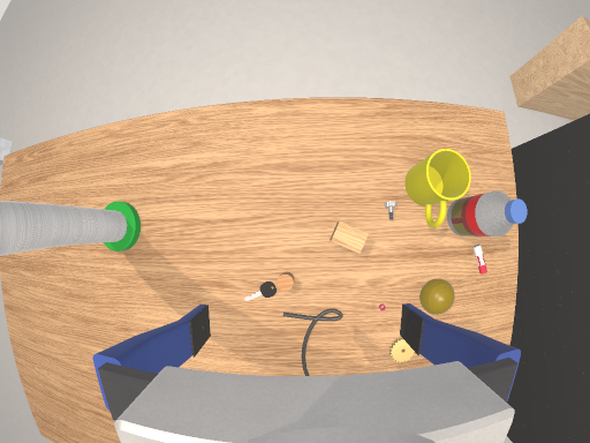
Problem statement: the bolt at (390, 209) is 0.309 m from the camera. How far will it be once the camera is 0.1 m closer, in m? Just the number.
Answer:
0.209
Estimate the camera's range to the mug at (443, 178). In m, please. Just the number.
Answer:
0.309
